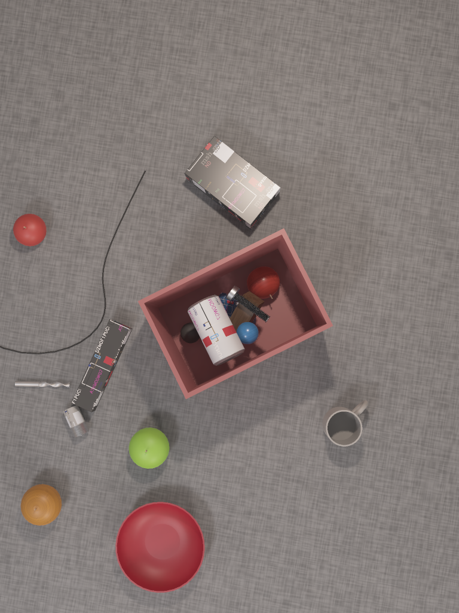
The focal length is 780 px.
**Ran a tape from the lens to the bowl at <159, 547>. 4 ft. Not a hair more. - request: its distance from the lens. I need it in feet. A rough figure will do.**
4 ft.

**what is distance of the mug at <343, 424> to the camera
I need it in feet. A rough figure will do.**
About 4 ft.

